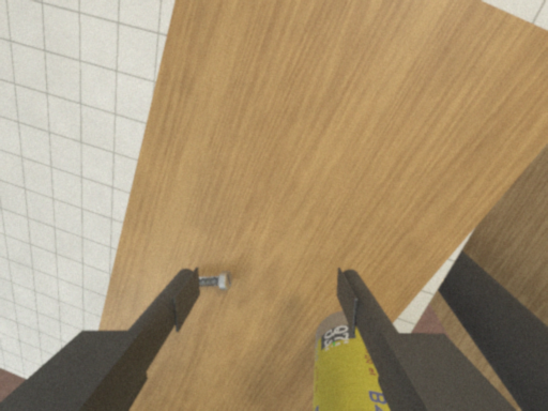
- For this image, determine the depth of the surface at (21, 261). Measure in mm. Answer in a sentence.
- The camera sees the surface at (21, 261) at a depth of 246 millimetres.
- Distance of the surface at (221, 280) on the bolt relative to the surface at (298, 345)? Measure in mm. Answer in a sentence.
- The distance from the surface at (221, 280) on the bolt to the surface at (298, 345) is 90 millimetres.
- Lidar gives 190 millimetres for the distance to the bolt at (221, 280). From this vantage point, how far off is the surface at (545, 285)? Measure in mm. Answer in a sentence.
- The distance from the camera to the surface at (545, 285) is 441 millimetres.
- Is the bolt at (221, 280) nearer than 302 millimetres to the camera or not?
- Yes
